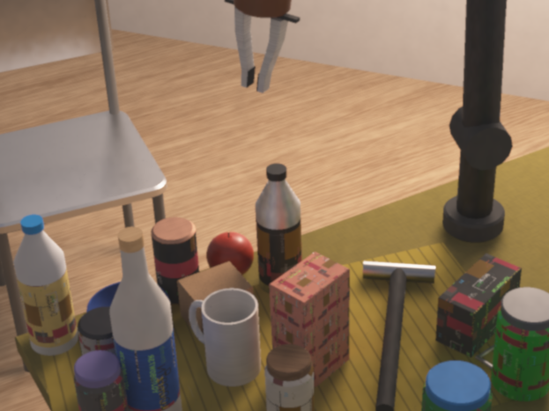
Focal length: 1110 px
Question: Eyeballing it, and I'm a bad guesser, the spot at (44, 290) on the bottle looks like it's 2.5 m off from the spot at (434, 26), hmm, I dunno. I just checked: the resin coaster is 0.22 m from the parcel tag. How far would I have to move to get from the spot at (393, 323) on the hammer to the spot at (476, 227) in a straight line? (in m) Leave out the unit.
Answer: 0.27

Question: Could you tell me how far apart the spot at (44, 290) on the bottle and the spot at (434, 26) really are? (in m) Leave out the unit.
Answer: 2.62

